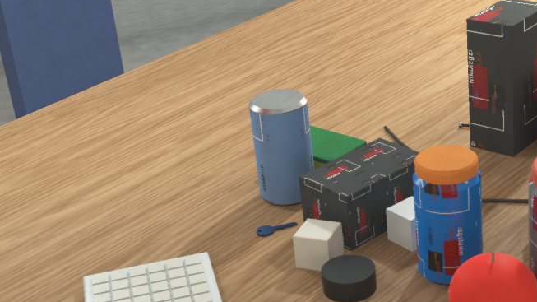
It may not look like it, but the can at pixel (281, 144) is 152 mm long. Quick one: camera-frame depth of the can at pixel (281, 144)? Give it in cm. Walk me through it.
Physical size = 15.2 cm (given)
Edges: (276, 89), (289, 205)
Size in pixels = sqrt((289 - 276)**2 + (205 - 89)**2) = 117 px
Focal length ~ 1050 px
Depth = focal length * physical size / size in pixels = 1050 * 15.2 / 117 = 136.4 cm
